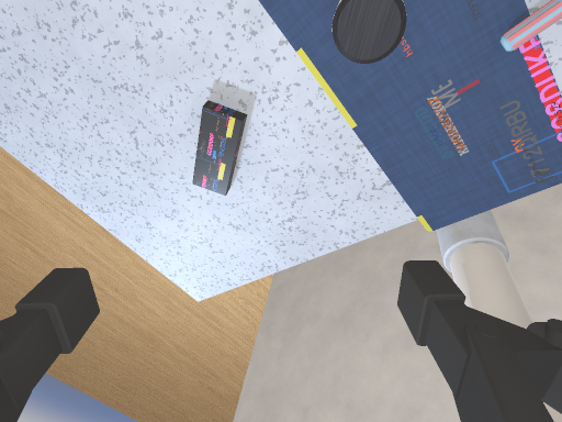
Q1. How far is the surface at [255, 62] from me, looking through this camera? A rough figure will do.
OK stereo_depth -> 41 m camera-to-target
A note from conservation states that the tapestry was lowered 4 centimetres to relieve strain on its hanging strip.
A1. I think there's been a mix-up: it looks like 41 centimetres, not 41 m.

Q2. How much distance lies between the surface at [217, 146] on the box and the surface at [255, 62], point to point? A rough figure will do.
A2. 12 centimetres

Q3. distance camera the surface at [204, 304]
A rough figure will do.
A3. 209 centimetres

